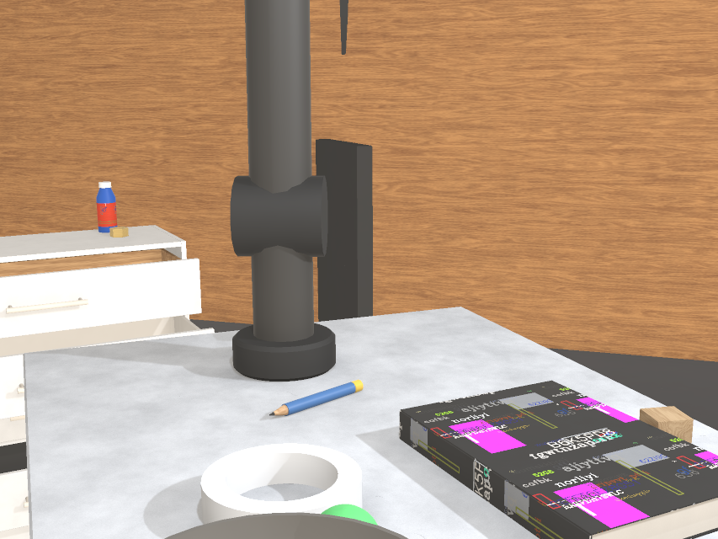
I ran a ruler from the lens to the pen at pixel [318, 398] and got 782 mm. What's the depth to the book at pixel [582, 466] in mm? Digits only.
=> 599
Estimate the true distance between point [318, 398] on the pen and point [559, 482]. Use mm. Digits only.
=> 269
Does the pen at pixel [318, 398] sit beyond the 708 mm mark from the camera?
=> yes
